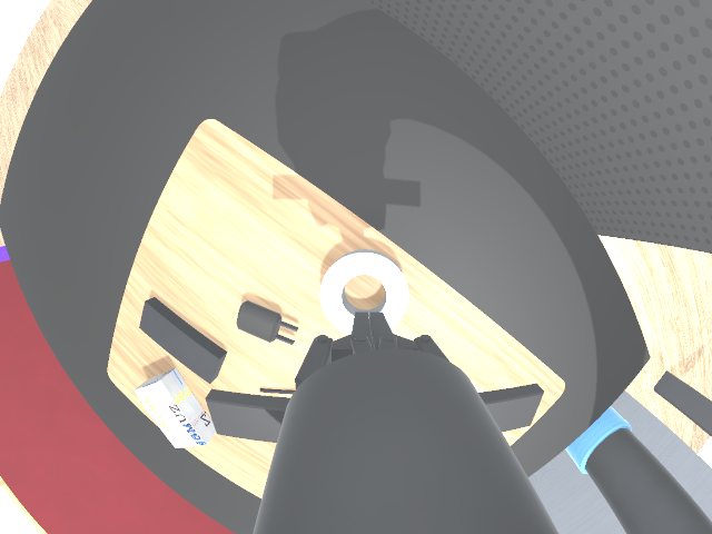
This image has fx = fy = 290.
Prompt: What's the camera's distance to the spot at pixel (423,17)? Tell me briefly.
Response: Around 38 cm.

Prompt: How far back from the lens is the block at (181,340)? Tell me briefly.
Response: The camera is 22.5 cm from the block at (181,340).

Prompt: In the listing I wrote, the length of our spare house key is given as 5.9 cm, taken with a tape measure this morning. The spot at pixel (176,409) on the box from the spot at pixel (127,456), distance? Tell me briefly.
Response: ~41.9 cm

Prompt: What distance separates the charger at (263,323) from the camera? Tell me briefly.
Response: Somewhere near 21.5 cm.

